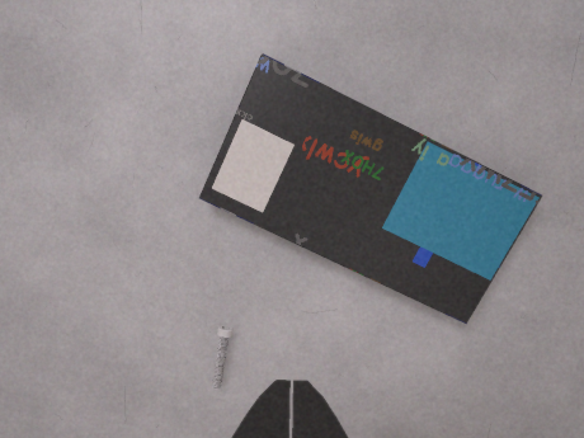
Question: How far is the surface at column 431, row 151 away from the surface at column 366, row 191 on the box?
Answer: 1.6 inches or so.

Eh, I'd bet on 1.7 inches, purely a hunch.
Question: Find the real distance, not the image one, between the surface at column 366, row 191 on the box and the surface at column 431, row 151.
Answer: Roughly 1.6 inches in a straight line.

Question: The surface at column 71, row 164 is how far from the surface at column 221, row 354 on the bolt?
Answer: Roughly 5.7 inches.

